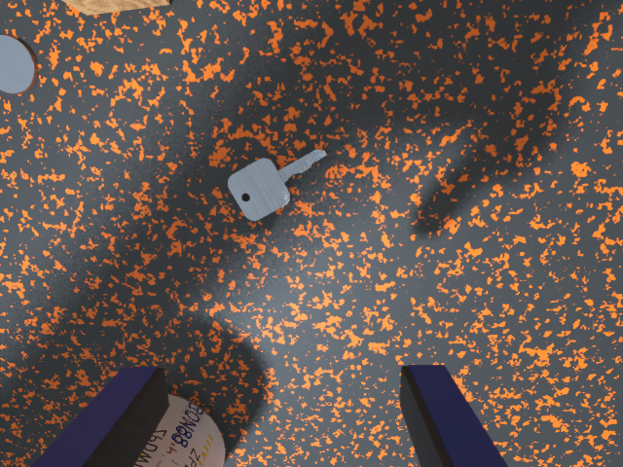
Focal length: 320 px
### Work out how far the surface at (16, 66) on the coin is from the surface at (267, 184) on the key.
It comes to 12.3 cm.

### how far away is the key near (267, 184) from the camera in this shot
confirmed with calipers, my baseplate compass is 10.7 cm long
It's 14.8 cm away.

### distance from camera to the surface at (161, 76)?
Estimated at 14.3 cm.

